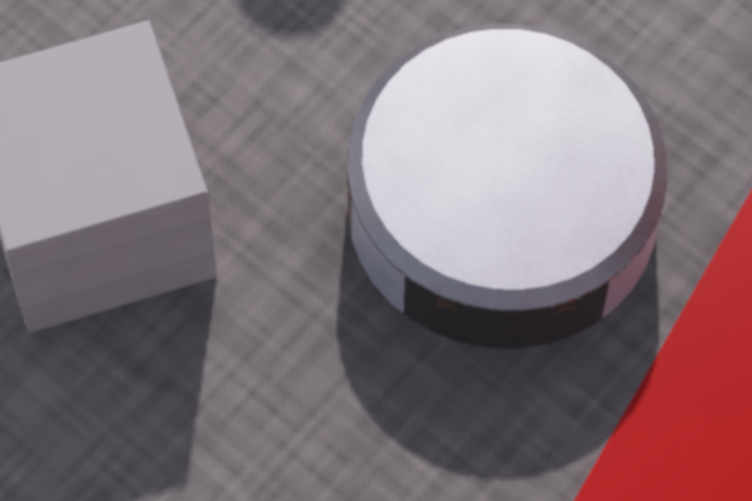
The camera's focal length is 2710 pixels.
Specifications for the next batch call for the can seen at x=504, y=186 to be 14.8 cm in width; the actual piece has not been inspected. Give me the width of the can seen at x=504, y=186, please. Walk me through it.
Distance ≈ 71.6 cm
Edges: (347, 186), (665, 186)
Size in pixels = 665 - 347 = 318 px
Physical size = distance * size in pixels / focal length = 71.6 * 318 / 2710 = 8.4 cm
